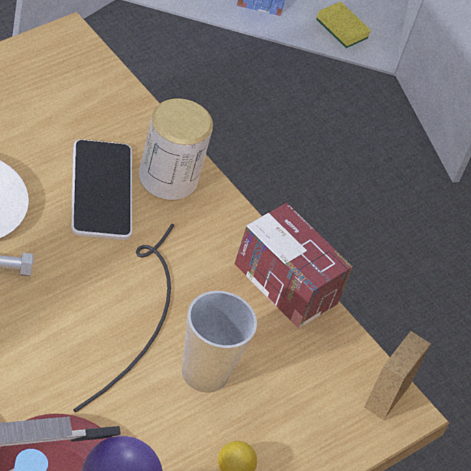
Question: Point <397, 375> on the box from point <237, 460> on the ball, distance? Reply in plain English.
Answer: Around 0.2 m, point to point.

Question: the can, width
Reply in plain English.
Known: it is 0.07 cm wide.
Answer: It looks closer to 0.07 m, so I'd double-check that 0.07 cm.

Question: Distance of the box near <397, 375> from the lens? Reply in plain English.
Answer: Its depth is about 1.79 m.

